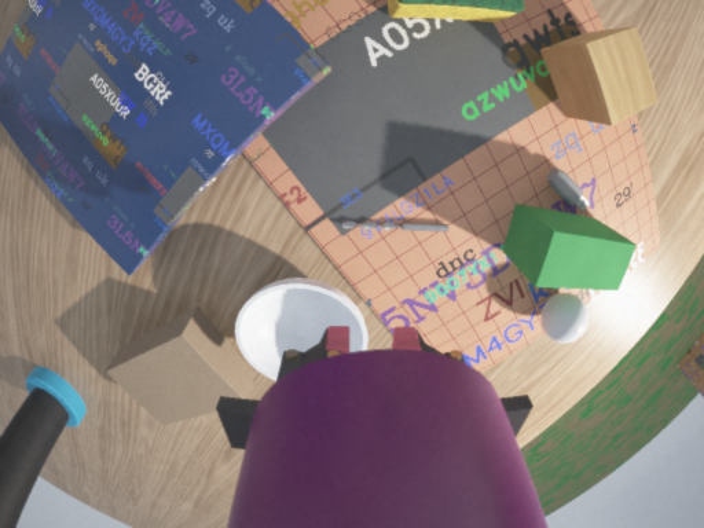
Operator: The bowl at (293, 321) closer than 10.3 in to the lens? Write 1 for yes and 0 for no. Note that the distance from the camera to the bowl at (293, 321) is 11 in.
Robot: 0
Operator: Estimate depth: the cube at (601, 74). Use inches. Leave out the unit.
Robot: 5.7
